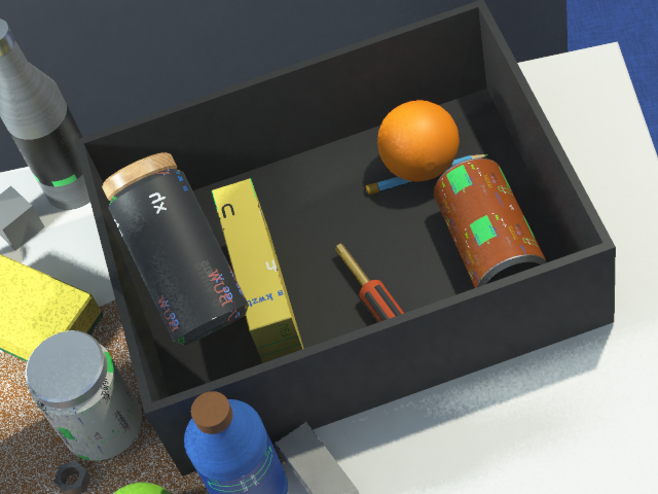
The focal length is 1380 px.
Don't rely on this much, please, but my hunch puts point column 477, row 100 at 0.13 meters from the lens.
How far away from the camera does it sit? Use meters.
1.368 meters
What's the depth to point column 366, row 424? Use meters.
1.197 meters
